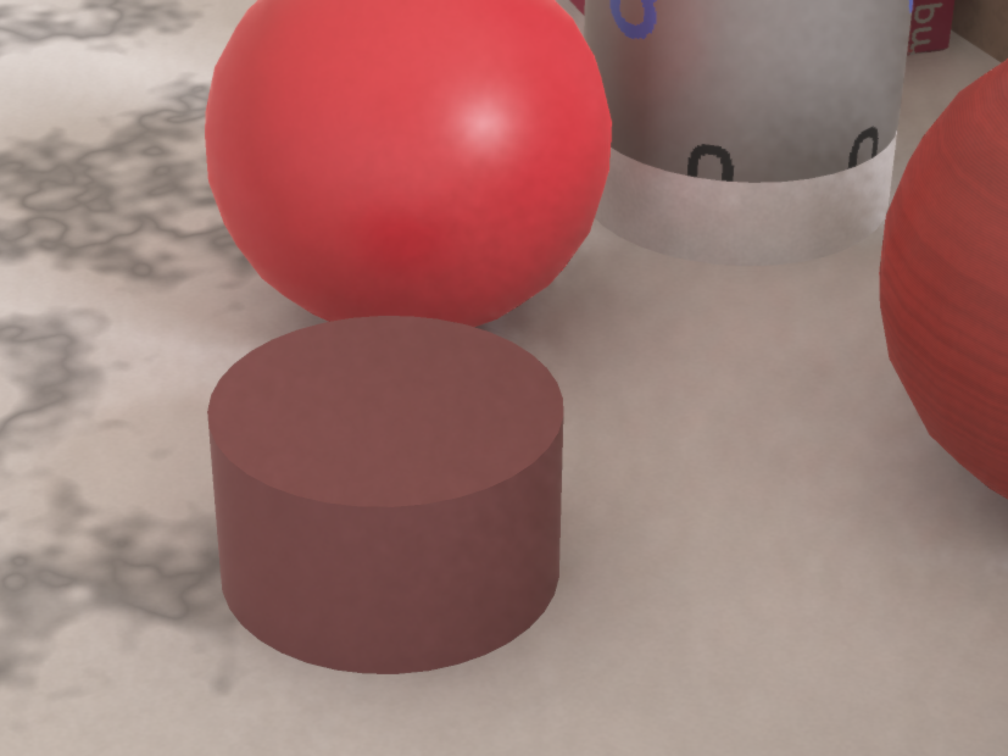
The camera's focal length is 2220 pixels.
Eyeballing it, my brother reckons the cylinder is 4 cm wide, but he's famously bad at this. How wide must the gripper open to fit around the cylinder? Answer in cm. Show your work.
Distance from the camera ≈ 27.1 cm
Endpoints: (215, 495), (561, 495)
Size in pixels = 561 − 215 = 346 px
Real size = distance from the camera × size in pixels / focal length = 27.1 × 346 / 2220 = 4.2 cm
